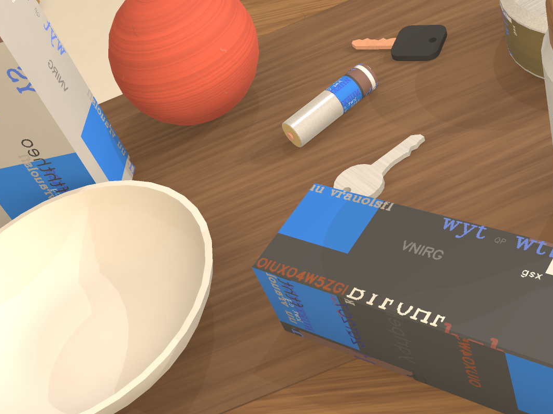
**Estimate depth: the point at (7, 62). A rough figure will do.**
Close to 14 inches.

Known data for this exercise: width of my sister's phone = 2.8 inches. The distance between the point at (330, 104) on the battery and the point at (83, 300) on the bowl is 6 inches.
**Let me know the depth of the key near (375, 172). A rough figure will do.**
16 inches from the camera.

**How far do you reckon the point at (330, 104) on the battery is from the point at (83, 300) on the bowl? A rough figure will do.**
I get 6 inches.

